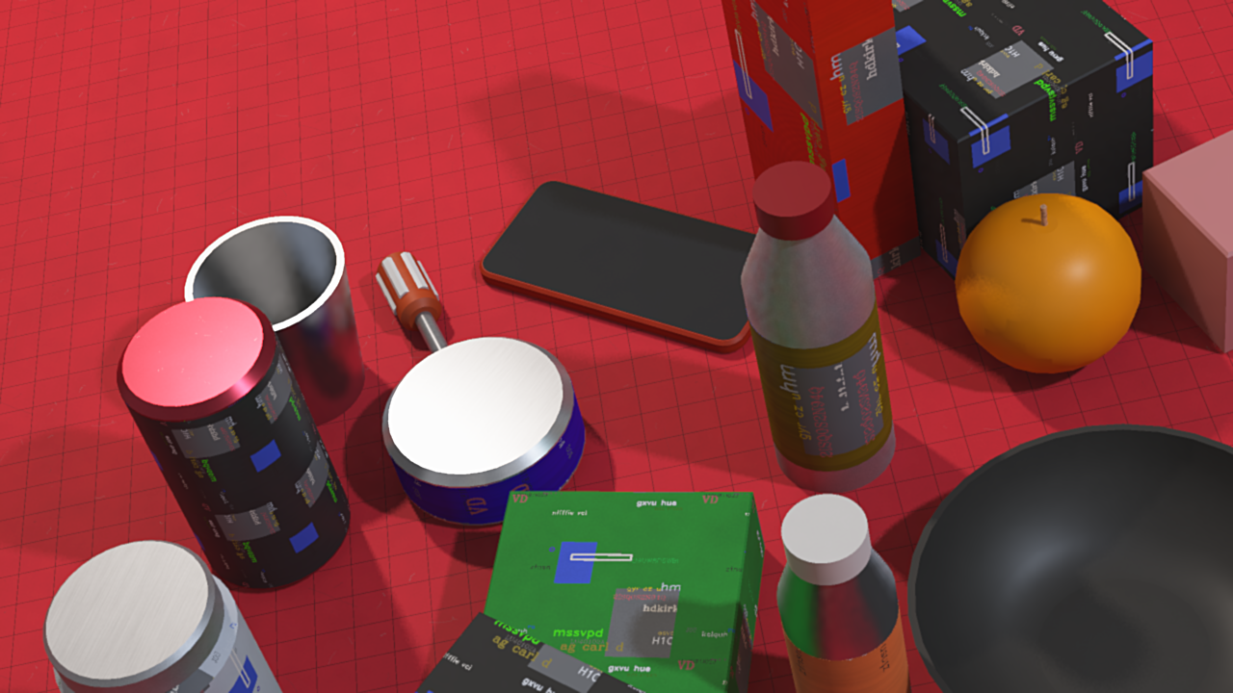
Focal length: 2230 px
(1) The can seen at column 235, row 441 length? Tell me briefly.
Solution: I make the can seen at column 235, row 441 about 0.132 m.
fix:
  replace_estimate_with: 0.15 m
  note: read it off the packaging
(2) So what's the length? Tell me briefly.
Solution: 0.15 m.
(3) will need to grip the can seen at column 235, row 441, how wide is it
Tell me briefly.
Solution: 0.073 m wide.
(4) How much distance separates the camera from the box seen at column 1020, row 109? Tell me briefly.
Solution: Depth: 1.063 m.
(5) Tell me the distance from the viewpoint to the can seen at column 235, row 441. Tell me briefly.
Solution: The camera is 1.008 m from the can seen at column 235, row 441.
